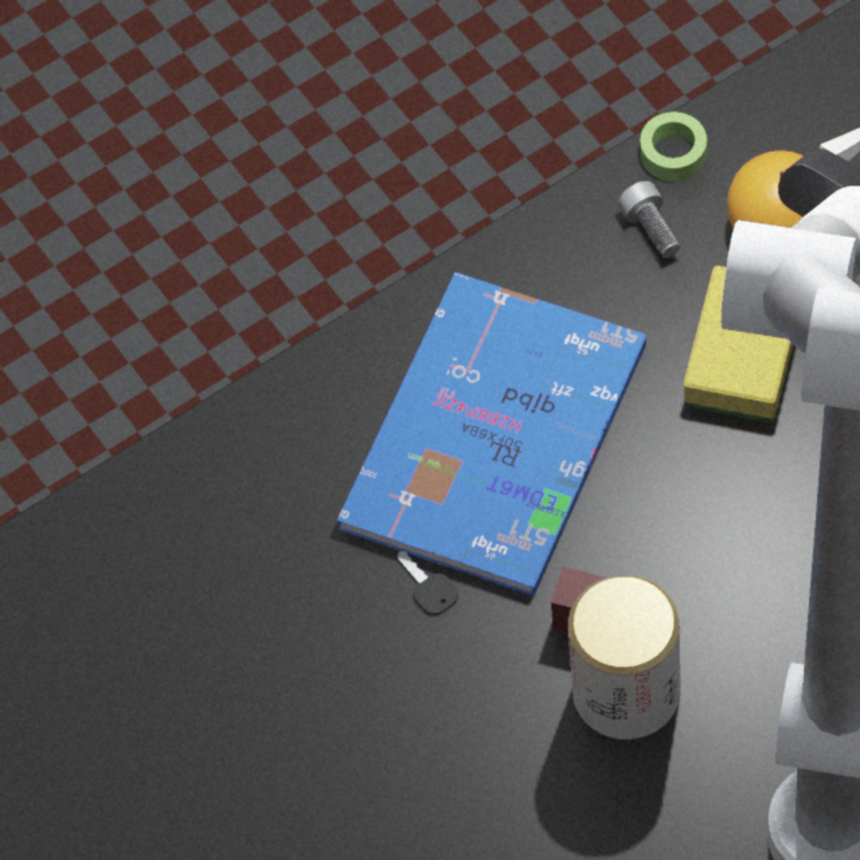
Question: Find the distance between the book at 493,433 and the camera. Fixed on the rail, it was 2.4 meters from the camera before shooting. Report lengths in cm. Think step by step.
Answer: Depth = 240.0 cm, as given
No estimate is needed, so the answer is 240.0 cm.
